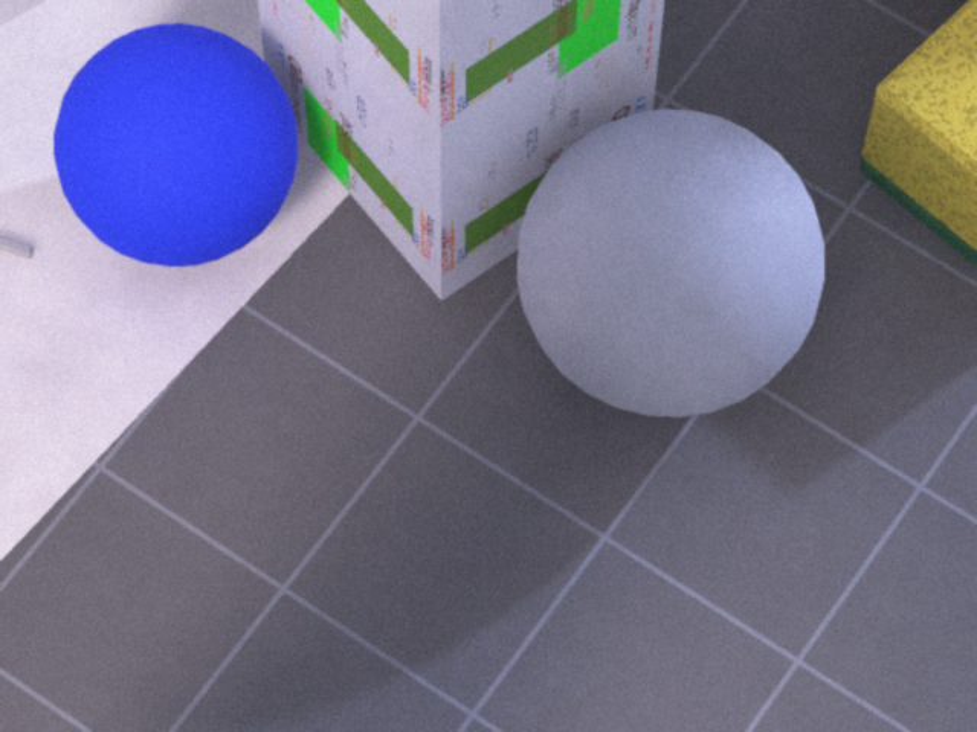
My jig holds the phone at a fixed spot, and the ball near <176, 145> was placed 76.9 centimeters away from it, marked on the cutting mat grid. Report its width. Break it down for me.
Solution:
Depth ≈ 76.9 cm (as stated)
Edges: (54, 144), (296, 144)
Size in pixels = 296 − 54 = 242 px
Focal length ≈ 3340 px
True size = depth × size in pixels / focal length = 76.9 × 242 / 3340 = 5.6 cm
